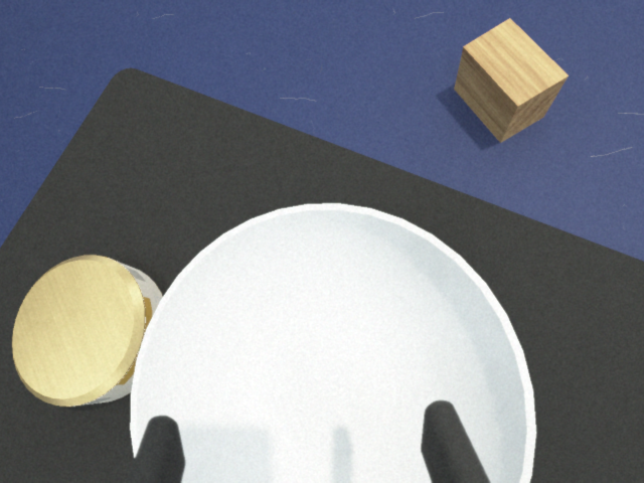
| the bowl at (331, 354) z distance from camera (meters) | 0.24 |
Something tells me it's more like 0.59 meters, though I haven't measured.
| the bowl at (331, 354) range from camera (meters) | 0.24 |
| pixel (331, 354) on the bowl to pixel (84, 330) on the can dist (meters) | 0.138 |
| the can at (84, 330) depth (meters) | 0.234 |
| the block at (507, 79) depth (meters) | 0.234 |
